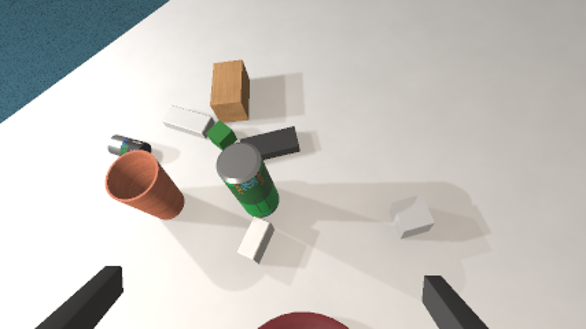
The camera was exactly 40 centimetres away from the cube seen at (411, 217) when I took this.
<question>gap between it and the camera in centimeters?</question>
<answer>40 cm</answer>
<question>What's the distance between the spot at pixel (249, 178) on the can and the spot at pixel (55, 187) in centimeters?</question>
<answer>34.7 cm</answer>
